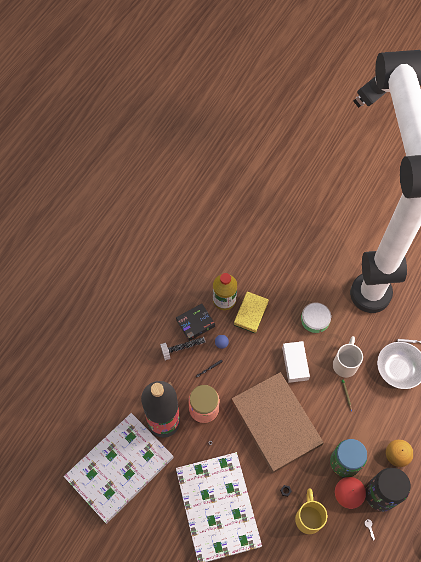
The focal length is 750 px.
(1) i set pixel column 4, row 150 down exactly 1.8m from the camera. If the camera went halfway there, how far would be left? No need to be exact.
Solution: 0.9m.
